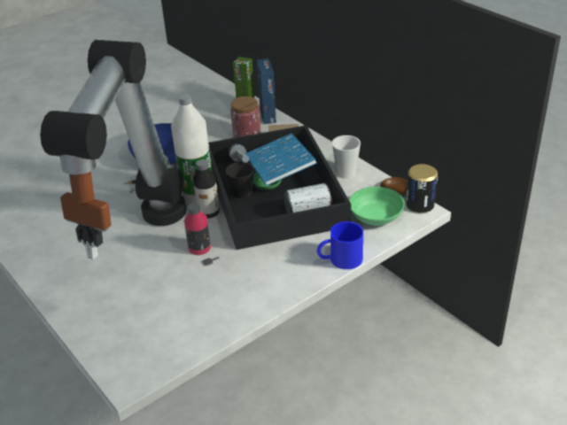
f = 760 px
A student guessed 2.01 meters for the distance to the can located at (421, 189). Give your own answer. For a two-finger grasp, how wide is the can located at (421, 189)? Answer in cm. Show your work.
Distance from the camera ≈ 194.7 cm
Endpoints: (408, 187), (435, 189)
Apparent span = sqrt((435 - 408)^2 + (189 - 187)^2) = 27 px
Physical span = distance from the camera * apparent span / focal length = 194.7 * 27 / 760 = 6.9 cm
